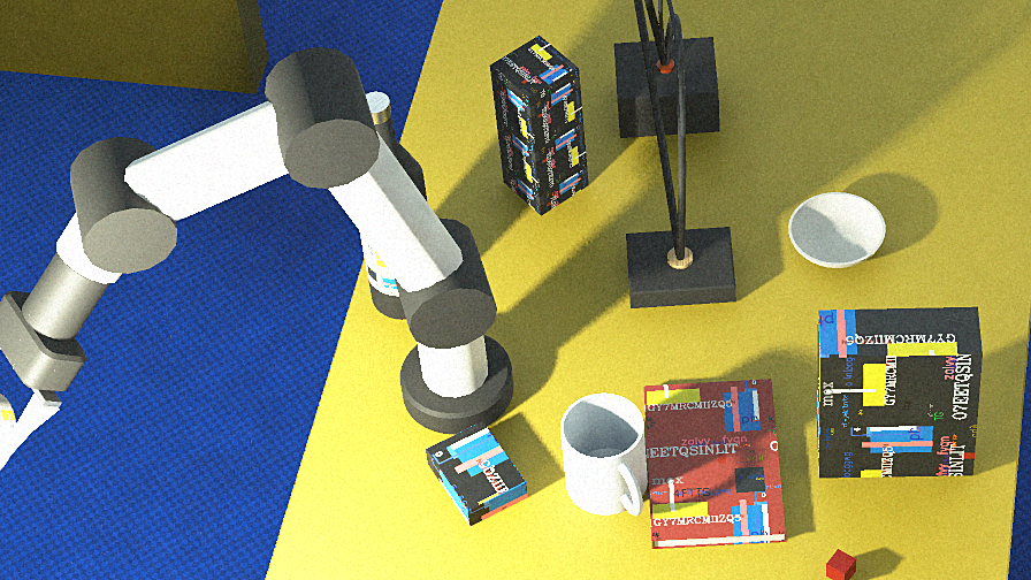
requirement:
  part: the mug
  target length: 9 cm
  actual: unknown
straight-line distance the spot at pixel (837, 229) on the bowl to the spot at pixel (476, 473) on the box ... 51 cm
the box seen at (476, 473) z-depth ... 276 cm
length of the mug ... 12 cm
